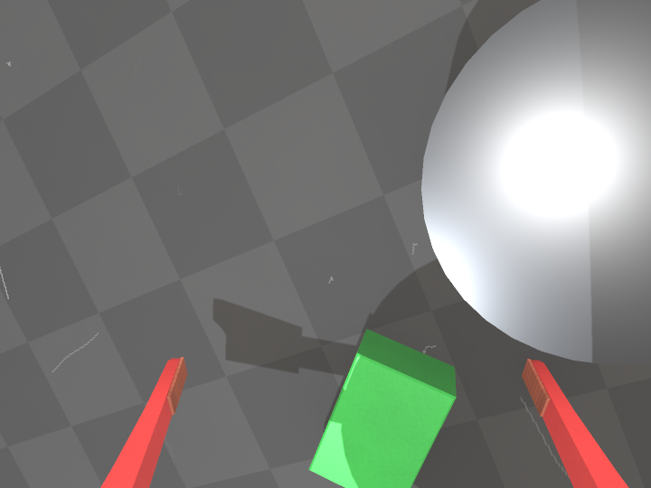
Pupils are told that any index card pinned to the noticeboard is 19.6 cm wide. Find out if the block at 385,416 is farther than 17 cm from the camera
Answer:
No.
